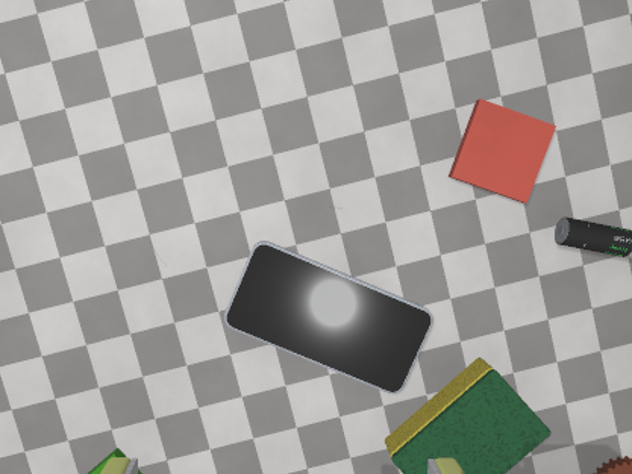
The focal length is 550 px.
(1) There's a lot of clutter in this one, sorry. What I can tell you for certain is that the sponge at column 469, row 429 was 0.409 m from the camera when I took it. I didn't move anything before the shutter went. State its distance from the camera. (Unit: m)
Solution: 0.409 m
